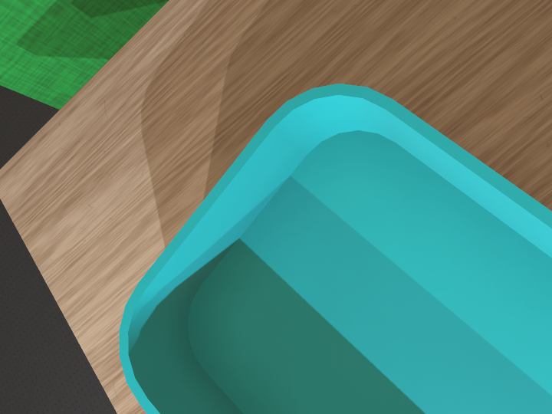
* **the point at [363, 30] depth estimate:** 32 cm.
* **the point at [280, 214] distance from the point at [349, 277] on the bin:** 6 cm.
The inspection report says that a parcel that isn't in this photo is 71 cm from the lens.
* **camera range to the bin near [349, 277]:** 30 cm.
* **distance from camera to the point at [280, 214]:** 32 cm.
